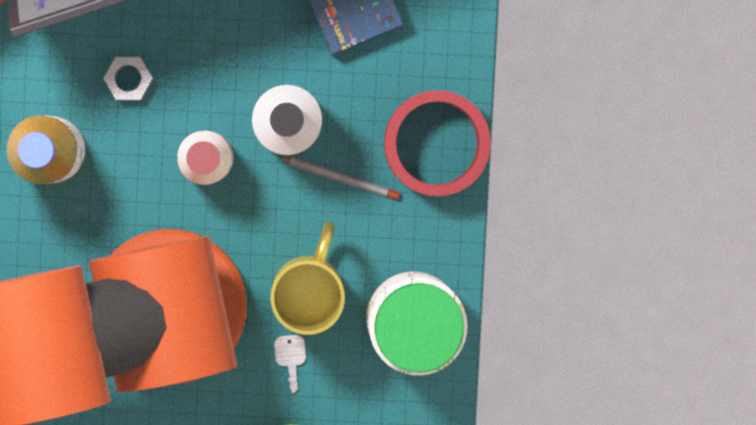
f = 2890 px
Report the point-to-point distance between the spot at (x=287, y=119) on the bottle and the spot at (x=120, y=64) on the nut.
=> 0.7 feet.
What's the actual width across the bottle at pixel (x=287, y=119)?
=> 0.2 feet.
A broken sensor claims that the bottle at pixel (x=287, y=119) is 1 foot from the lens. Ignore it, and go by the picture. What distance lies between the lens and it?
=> 8.3 feet.
